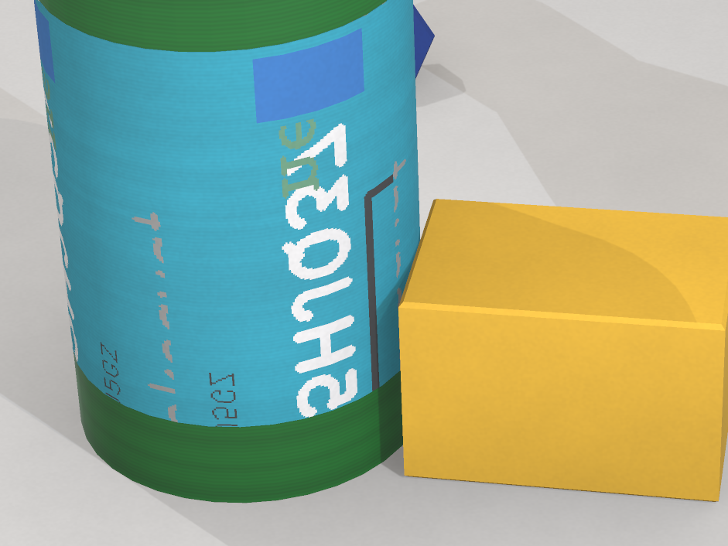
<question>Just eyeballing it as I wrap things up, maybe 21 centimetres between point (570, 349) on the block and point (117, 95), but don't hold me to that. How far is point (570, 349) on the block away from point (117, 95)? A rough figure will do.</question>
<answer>8 centimetres</answer>
